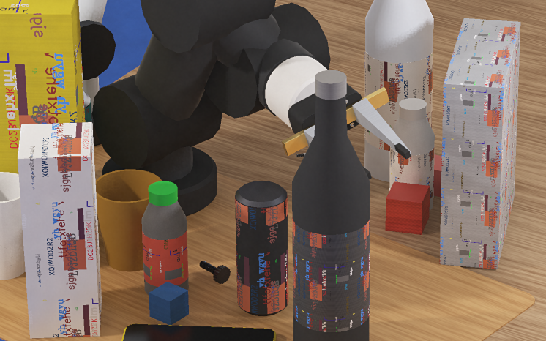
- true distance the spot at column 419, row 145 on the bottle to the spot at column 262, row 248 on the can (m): 0.28
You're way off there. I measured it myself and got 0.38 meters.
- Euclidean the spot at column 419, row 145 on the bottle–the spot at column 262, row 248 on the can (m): 0.38
